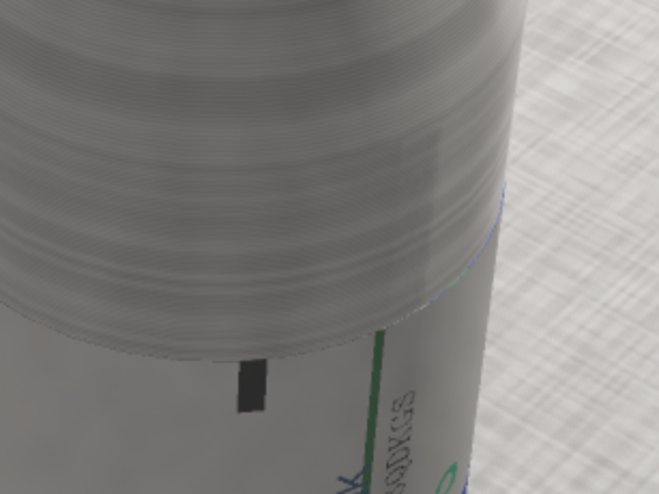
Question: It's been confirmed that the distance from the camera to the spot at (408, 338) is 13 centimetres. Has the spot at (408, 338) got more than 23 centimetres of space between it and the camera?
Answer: No.

